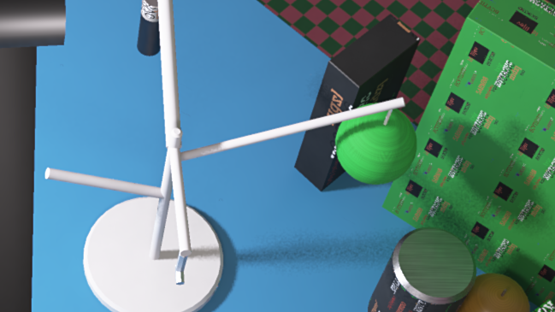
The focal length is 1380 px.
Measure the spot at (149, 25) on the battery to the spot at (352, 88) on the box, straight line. 18.2 centimetres
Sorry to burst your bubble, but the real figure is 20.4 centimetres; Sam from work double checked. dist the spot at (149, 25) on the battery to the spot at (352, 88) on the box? 20.4 centimetres
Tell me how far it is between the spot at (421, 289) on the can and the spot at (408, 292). 1.3 centimetres
